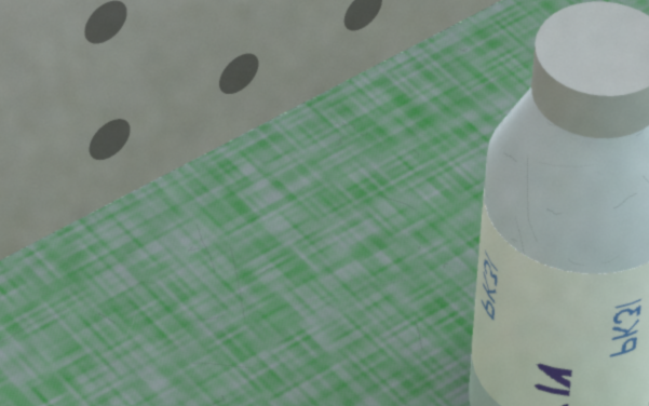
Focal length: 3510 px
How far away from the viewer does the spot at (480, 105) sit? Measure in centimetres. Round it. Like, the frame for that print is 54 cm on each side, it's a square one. 92
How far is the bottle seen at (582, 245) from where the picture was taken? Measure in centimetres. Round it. 78
